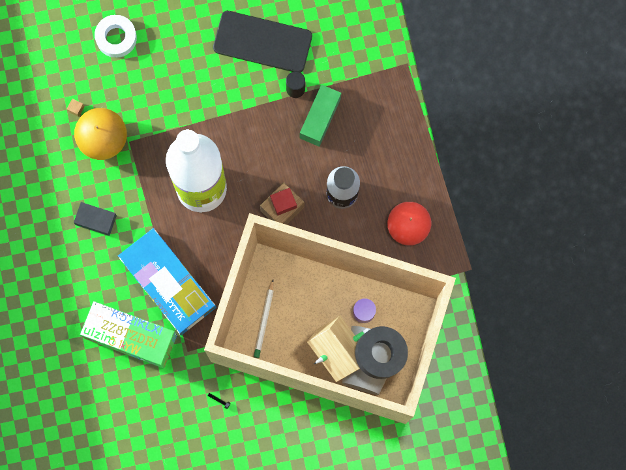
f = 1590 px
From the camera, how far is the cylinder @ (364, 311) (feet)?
Around 7.7 feet.

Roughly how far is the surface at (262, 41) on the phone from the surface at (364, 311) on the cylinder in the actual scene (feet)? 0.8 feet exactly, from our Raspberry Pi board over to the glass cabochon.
Around 1.5 feet.

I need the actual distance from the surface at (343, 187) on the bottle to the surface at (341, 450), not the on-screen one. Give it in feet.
Around 1.3 feet.

